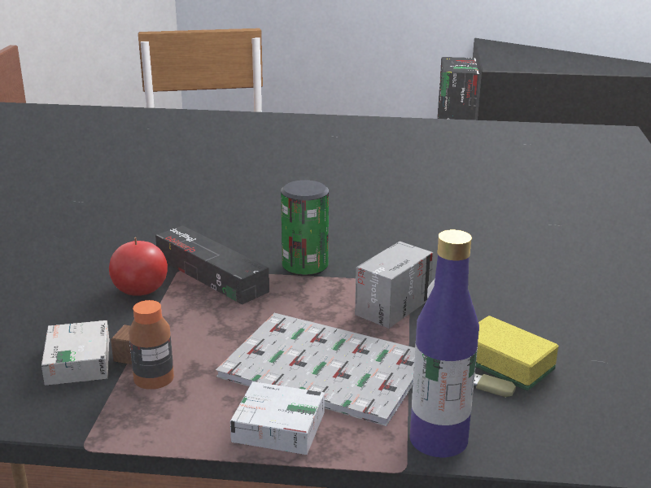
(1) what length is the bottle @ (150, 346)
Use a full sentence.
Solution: The overall length of the bottle @ (150, 346) works out to 99 millimeters.
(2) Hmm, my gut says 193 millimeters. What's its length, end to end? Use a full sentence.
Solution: The overall length of the bottle @ (150, 346) works out to 99 millimeters.
